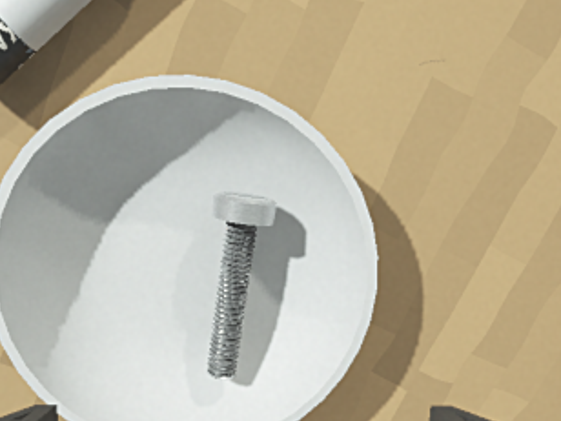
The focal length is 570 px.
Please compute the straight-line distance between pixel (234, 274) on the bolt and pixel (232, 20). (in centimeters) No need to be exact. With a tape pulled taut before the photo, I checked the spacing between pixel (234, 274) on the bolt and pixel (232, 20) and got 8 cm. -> 8 cm.
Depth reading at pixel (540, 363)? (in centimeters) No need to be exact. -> 22 cm.
